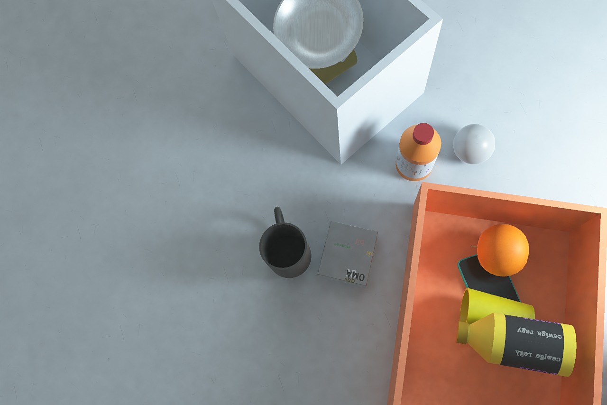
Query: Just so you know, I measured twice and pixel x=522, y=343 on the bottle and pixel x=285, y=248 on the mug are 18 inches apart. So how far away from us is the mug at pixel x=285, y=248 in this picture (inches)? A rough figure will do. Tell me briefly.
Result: The distance between the lens and the mug at pixel x=285, y=248 is 42 inches.
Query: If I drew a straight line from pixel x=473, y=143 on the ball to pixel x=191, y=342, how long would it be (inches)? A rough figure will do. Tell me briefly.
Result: The direct distance between pixel x=473, y=143 on the ball and pixel x=191, y=342 works out to 26 inches.
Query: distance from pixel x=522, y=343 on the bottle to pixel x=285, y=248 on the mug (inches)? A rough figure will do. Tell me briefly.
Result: From pixel x=522, y=343 on the bottle to pixel x=285, y=248 on the mug it is 18 inches.
